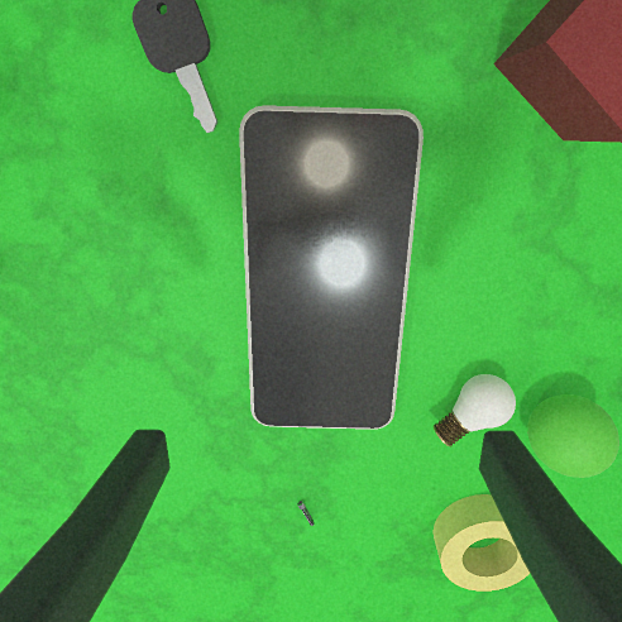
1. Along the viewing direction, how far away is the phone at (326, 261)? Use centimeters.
19.5 centimeters
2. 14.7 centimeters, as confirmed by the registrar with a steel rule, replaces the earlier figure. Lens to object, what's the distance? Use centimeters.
14.7 centimeters
